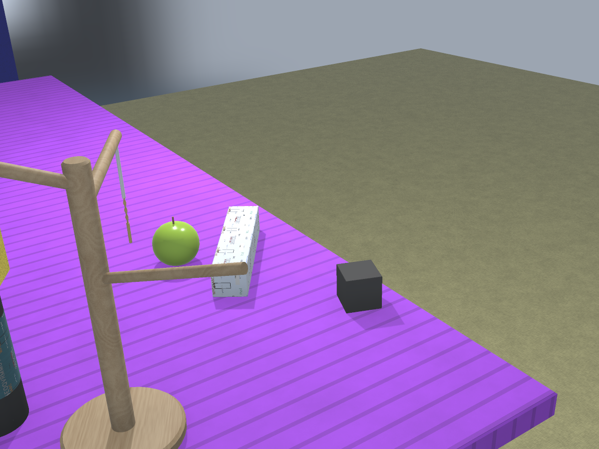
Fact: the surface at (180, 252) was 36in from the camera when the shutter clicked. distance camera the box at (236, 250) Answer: 35.3in
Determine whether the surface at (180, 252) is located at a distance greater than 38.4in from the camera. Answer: no
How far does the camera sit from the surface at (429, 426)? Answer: 25.3in
